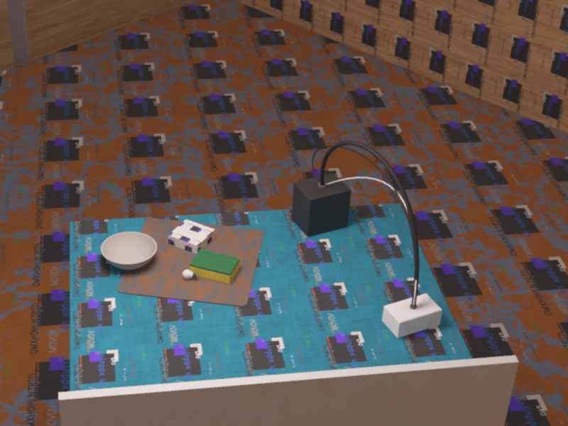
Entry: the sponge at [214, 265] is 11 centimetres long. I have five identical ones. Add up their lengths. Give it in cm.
55 centimetres

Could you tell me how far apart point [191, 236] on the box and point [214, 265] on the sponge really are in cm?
13 centimetres

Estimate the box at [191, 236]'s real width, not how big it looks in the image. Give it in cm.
9 centimetres

